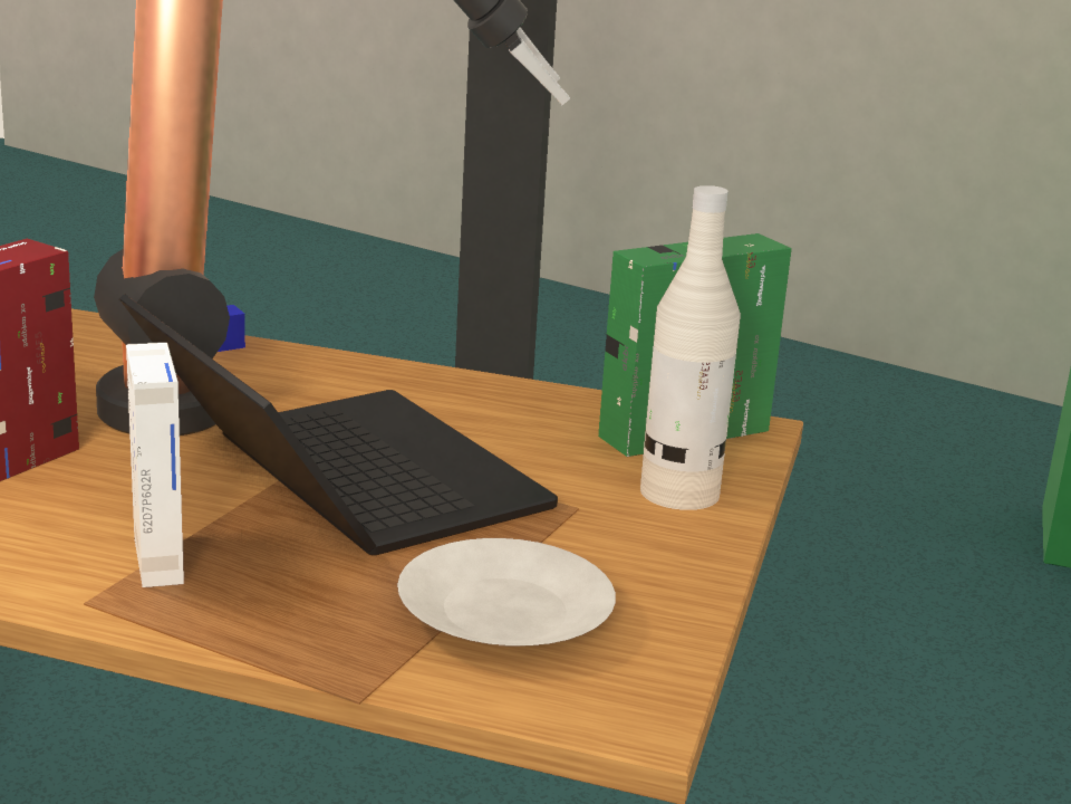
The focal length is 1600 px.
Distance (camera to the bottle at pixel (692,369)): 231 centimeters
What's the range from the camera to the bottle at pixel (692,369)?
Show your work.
Depth = 231.0 cm (as stated)
No estimate is needed, so the answer is 231.0 cm.
